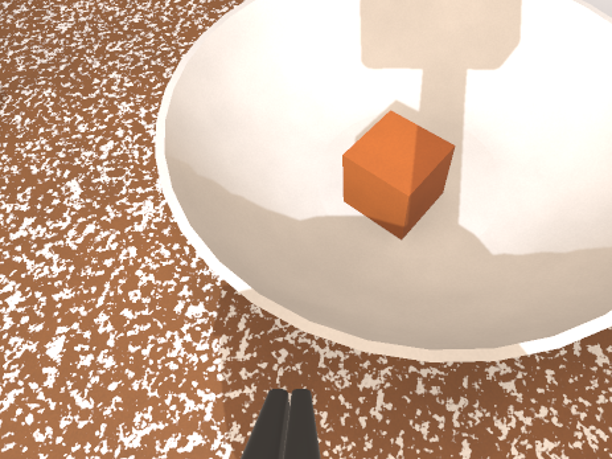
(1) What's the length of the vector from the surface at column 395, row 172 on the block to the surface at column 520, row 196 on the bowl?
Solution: approx. 2.4 inches
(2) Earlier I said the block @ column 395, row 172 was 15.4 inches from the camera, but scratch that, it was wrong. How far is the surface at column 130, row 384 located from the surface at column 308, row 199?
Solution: approx. 3.6 inches
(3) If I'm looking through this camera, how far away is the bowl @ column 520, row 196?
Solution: approx. 7.5 inches
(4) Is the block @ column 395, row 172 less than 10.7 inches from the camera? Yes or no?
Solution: yes
